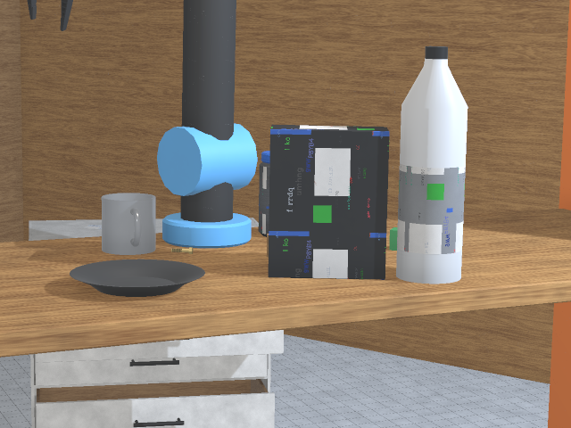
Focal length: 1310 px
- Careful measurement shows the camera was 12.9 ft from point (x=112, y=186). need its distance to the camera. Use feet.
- 12.9 ft
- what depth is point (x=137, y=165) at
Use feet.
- Roughly 12.7 ft
